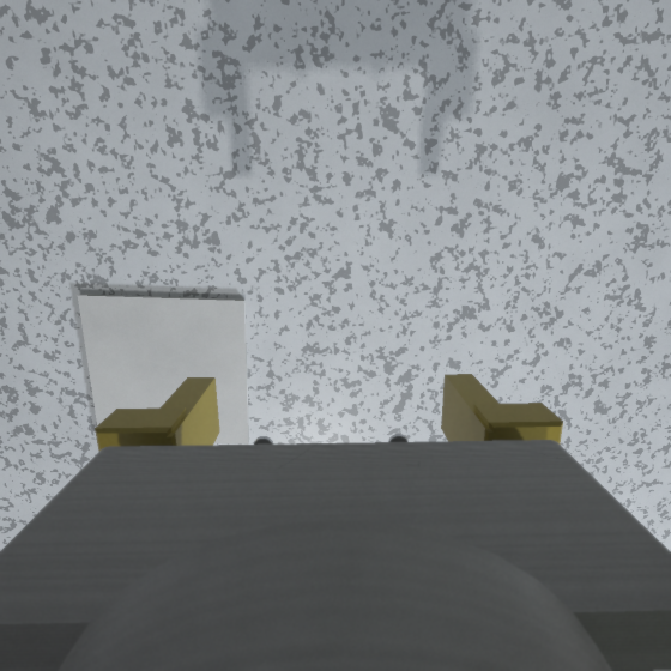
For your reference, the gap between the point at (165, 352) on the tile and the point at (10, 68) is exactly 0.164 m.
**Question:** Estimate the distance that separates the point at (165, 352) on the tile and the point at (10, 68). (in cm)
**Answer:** 16.4 centimeters

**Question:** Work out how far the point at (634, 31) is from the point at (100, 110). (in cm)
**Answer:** 27.6 centimeters

